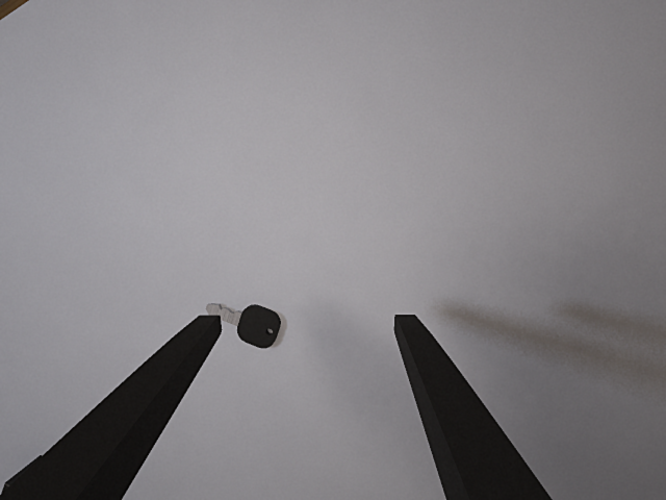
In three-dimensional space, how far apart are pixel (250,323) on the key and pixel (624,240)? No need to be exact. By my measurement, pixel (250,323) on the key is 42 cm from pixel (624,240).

From what you told me, 42 cm.

